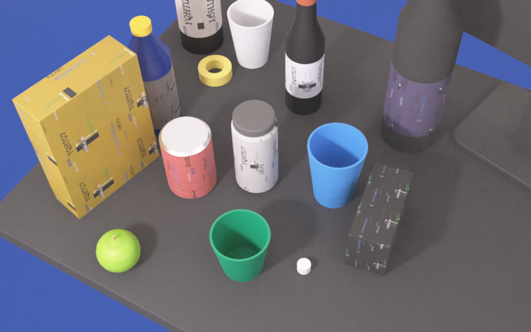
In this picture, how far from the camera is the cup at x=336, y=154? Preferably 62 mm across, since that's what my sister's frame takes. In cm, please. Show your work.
Actual size ≈ 7.6 cm
Opposite edges: (308, 156), (359, 173)
Apparent size = √((359 - 308)² + (173 - 156)²) = 54 px
Focal length ≈ 710 px
Distance = focal length · actual size / apparent size = 710 · 7.6 / 54 = 99.9 cm
